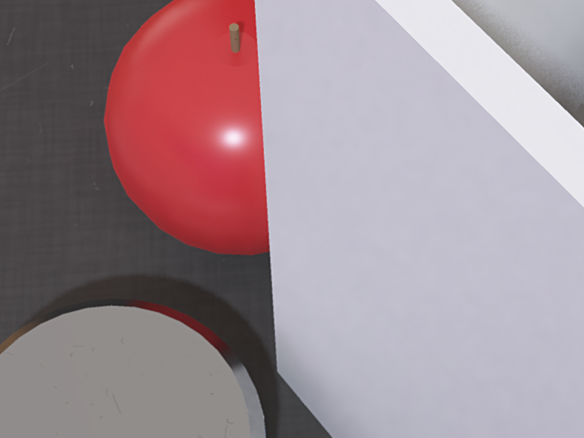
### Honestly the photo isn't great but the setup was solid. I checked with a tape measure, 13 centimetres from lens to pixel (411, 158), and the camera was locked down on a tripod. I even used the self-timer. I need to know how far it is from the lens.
13 centimetres.

